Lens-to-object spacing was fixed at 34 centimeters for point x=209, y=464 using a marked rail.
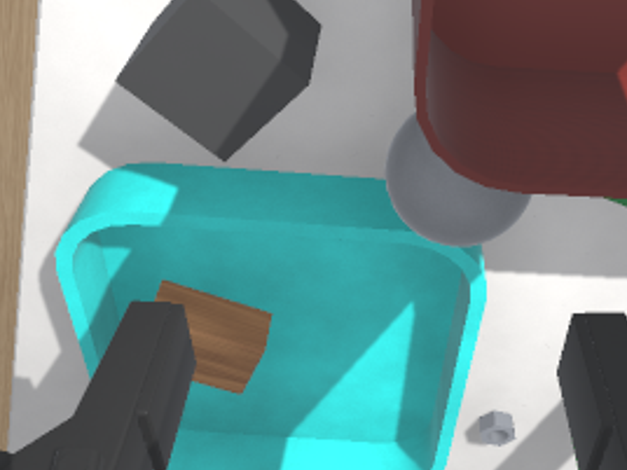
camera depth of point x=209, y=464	34 centimeters
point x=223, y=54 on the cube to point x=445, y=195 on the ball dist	7 centimeters
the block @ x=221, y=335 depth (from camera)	27 centimeters
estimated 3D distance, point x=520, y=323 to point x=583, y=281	3 centimeters
